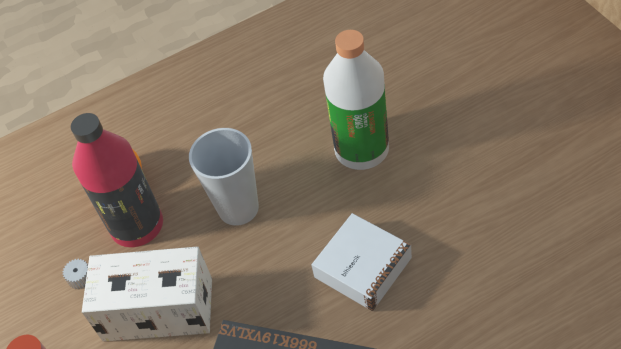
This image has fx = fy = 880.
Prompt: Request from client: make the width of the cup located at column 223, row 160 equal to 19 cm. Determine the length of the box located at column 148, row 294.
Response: Roughly 14 cm.

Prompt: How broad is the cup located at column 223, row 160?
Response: Probably around 6 cm.

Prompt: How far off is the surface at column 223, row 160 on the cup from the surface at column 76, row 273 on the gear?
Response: Around 21 cm.

